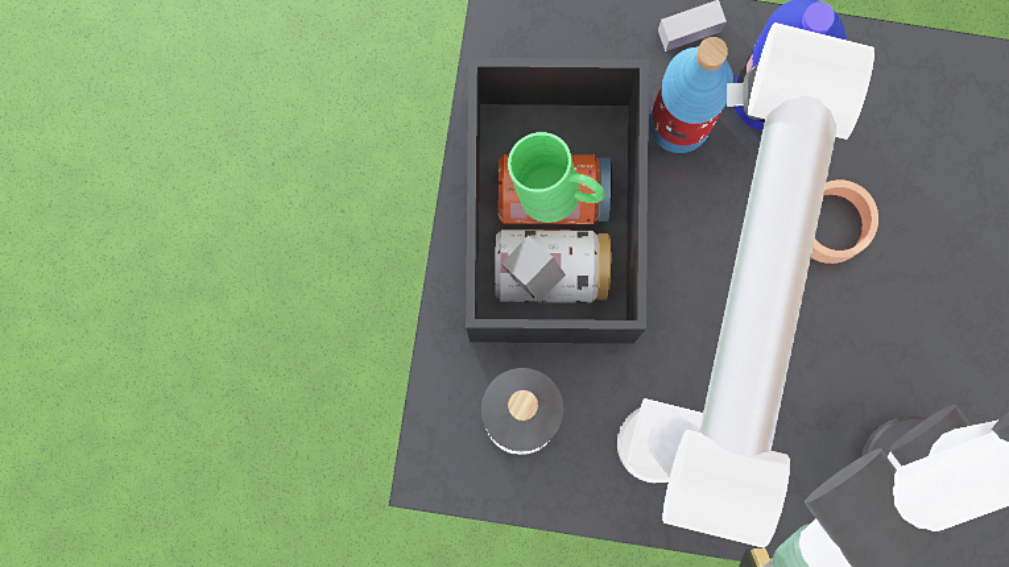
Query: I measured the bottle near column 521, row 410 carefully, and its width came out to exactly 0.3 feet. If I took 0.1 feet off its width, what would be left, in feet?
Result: 0.2 feet
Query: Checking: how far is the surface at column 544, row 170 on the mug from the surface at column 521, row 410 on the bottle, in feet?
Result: About 1.3 feet
